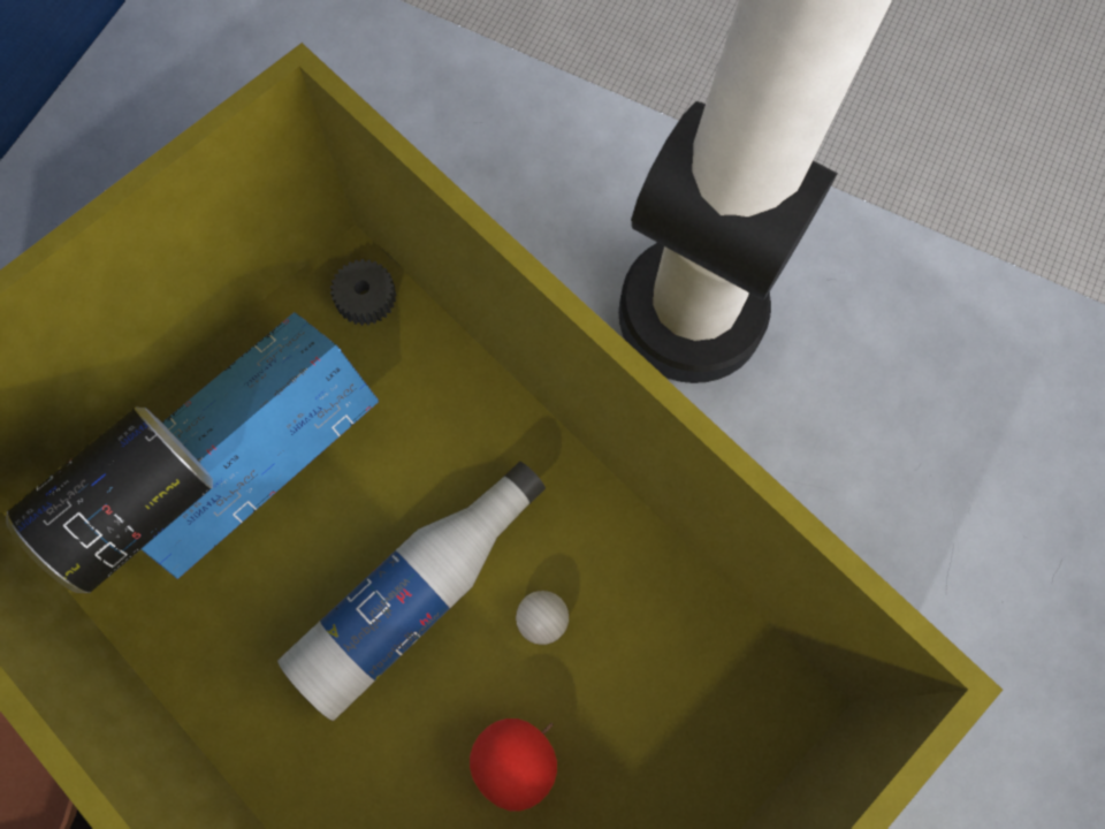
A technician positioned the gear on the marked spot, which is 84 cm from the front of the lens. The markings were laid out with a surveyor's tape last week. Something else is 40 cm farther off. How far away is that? 124 cm
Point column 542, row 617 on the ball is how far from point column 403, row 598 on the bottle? approximately 10.3 cm
